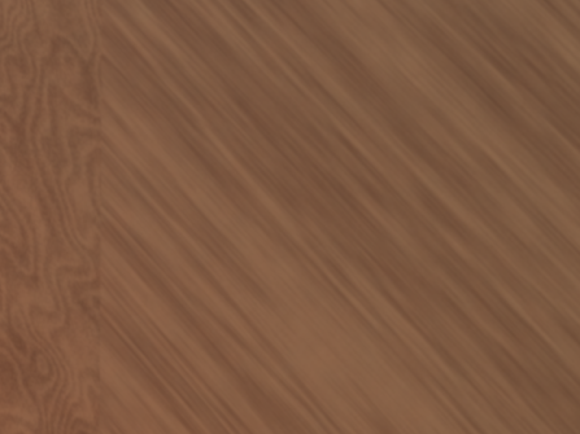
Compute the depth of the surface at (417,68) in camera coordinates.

34 inches.

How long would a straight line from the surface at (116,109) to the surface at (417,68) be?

5.8 inches.

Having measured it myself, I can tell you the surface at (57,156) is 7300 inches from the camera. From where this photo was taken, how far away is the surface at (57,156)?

It looks closer to 41.5 inches, so I'd double-check that 7300 inches.

